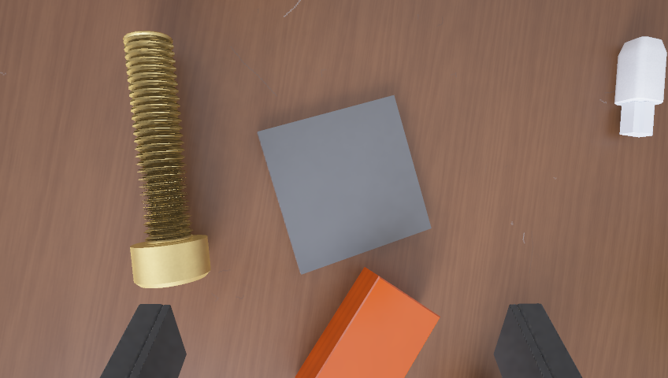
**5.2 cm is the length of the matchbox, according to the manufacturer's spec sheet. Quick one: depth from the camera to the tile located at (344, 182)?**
16.1 cm

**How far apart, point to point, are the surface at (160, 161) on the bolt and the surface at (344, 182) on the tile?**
6.8 cm

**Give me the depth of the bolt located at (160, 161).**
13.3 cm

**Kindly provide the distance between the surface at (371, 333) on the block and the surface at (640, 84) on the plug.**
16.5 cm

